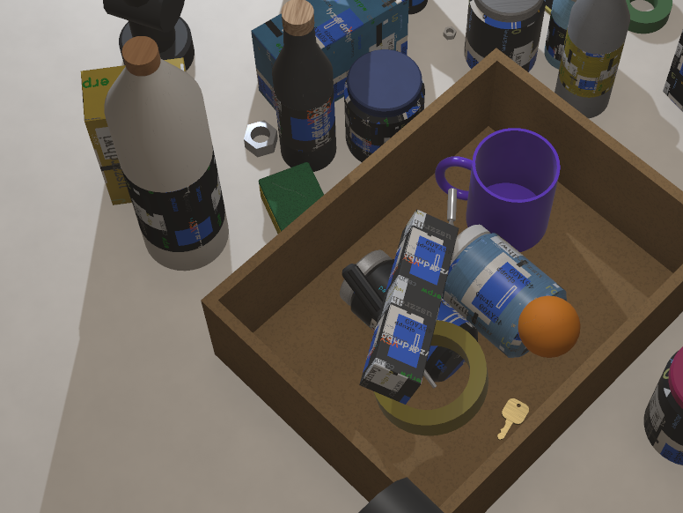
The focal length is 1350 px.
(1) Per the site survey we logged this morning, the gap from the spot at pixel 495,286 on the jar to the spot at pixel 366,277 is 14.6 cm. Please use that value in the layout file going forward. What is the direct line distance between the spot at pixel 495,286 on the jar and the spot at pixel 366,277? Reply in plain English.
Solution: I get 14.6 cm.
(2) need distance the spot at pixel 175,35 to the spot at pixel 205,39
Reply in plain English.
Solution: 5.9 cm
